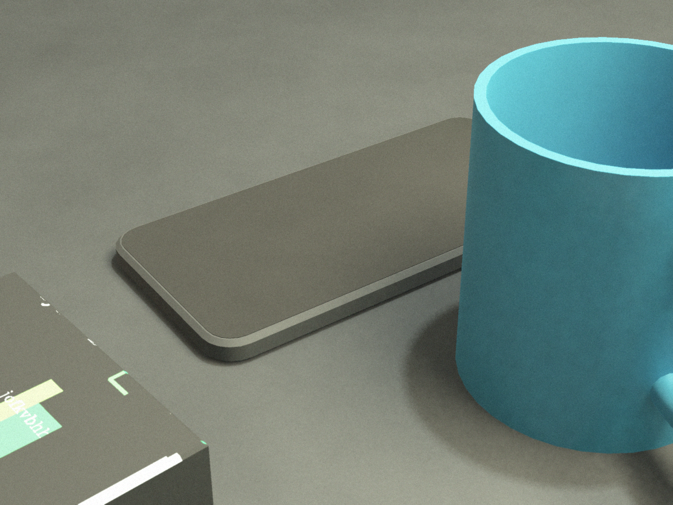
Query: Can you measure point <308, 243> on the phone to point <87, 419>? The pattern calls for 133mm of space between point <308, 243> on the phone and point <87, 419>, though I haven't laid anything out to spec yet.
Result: 128mm
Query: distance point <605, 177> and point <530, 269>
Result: 33mm
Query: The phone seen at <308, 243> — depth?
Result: 370mm
